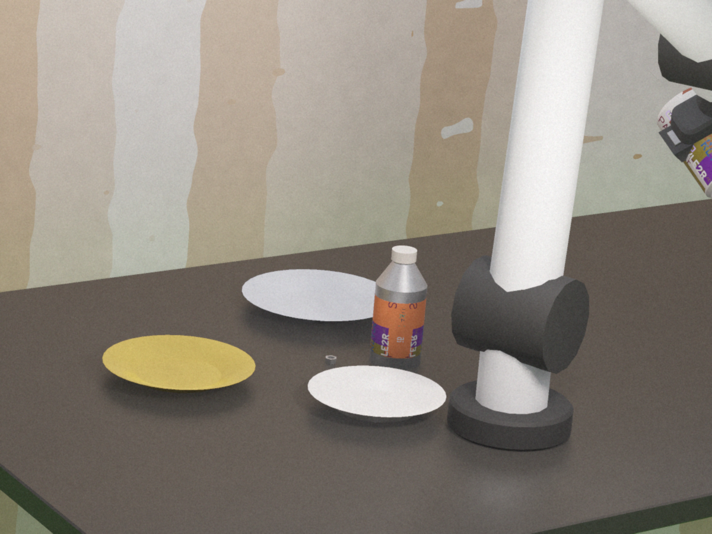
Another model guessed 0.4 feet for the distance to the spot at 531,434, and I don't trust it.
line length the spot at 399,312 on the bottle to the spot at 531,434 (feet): 0.9
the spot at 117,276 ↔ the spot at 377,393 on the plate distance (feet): 2
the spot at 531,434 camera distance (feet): 9.6
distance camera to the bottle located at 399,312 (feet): 10.3
